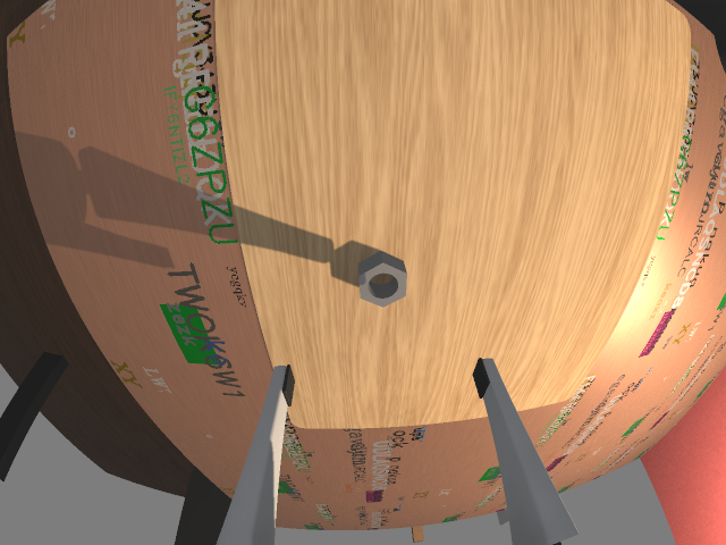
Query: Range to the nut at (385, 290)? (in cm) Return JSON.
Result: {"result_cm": 18}
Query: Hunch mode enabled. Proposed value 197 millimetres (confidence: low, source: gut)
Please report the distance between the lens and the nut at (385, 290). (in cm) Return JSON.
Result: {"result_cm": 18}
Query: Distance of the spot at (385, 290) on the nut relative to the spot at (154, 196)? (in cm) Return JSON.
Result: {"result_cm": 14.7}
